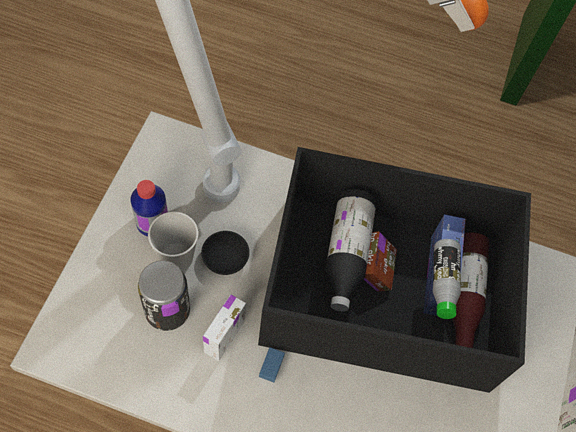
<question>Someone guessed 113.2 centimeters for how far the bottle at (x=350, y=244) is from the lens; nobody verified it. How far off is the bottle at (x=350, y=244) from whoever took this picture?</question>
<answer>Around 124.7 centimeters.</answer>
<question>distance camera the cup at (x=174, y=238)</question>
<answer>Around 133.5 centimeters.</answer>
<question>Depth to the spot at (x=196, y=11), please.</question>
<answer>Around 253.3 centimeters.</answer>
